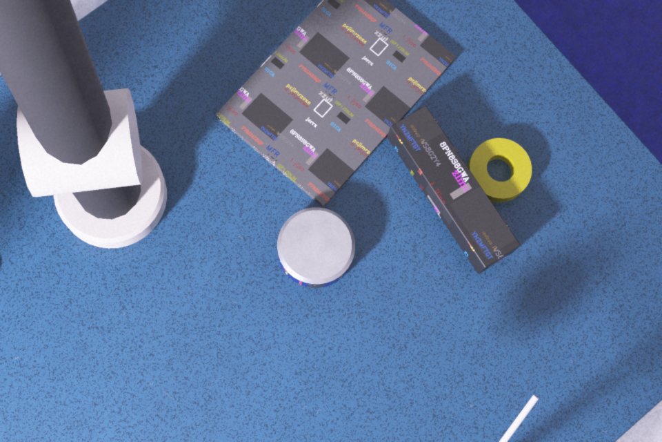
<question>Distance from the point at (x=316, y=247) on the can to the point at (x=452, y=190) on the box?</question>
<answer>Approx. 16.3 cm</answer>
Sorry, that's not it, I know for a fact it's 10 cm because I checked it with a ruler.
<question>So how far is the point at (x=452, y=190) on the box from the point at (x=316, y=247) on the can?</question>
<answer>10 cm</answer>
